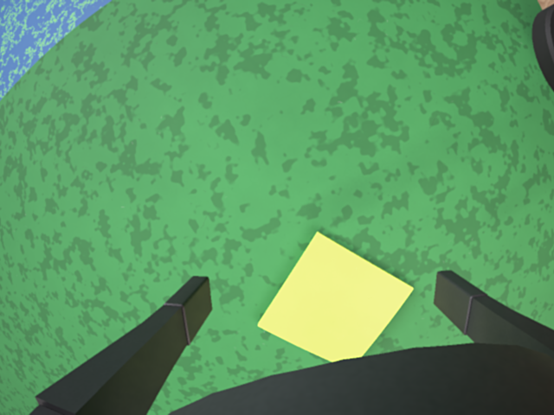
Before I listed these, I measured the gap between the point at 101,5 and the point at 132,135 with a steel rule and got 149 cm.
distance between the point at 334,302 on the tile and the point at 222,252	9 cm
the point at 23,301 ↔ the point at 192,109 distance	30 cm
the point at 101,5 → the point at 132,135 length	149 cm
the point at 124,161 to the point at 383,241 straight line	21 cm
